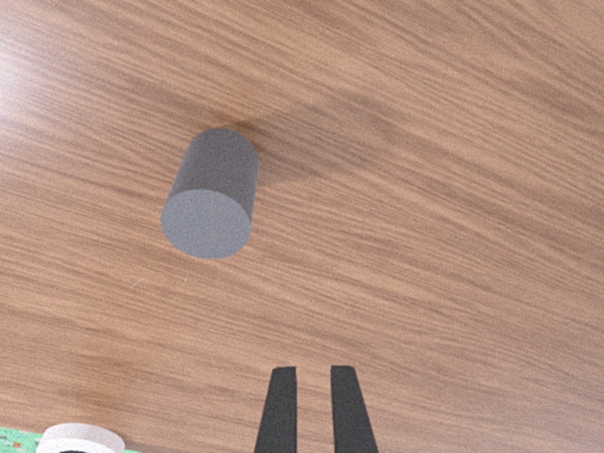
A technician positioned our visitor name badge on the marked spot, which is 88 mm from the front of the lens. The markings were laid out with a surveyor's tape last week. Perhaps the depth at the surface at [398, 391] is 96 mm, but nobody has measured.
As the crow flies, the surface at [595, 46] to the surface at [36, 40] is 296 mm.
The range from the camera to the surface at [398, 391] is 443 mm.
